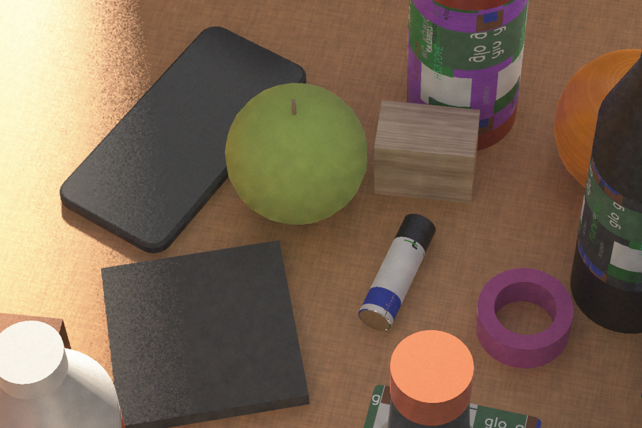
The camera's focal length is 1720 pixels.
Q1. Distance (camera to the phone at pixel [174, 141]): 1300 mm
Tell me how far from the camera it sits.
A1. 1300 mm

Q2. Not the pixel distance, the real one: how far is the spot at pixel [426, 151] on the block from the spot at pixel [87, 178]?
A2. 254 mm

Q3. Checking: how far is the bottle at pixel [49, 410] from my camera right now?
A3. 973 mm

